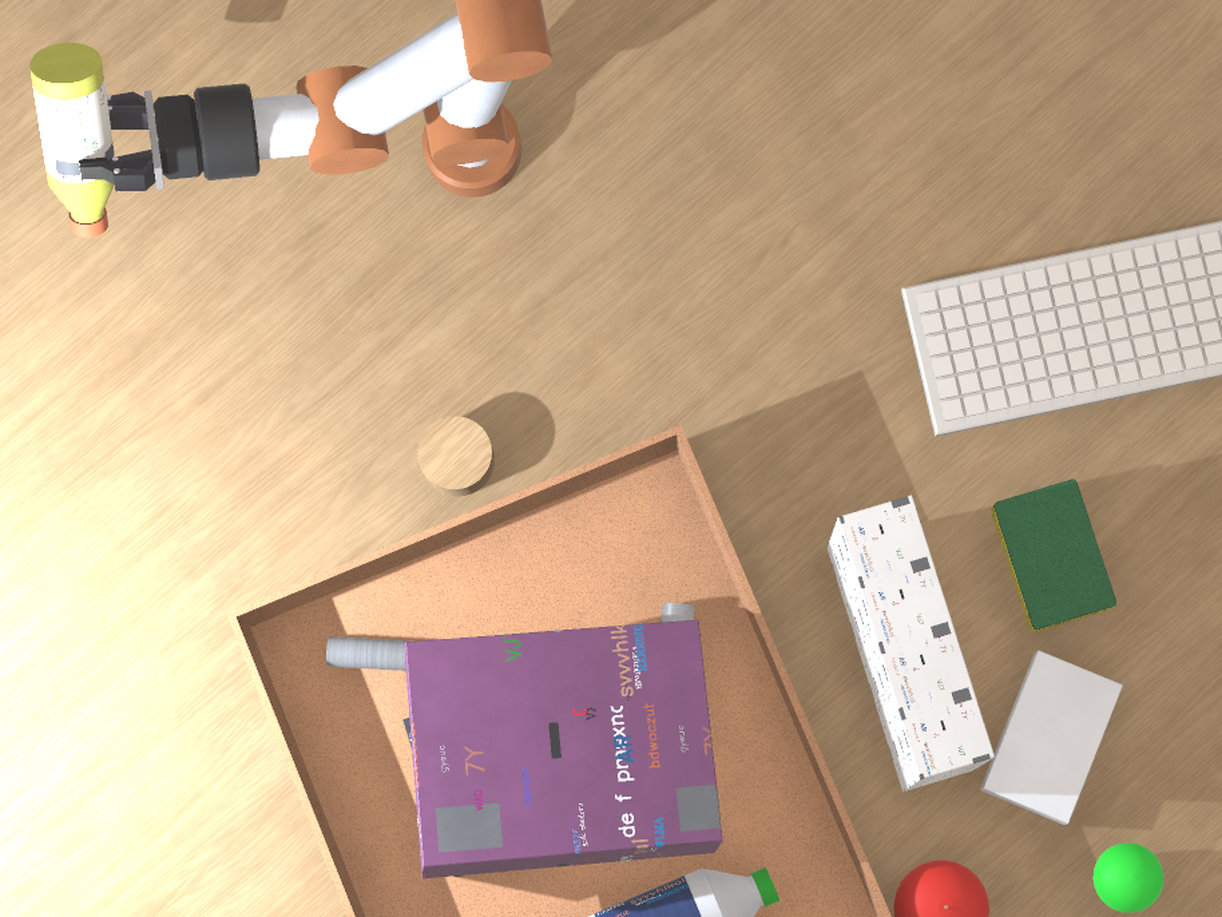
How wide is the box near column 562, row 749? About 0.23 meters.
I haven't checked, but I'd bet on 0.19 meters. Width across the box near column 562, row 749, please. About 0.23 meters.
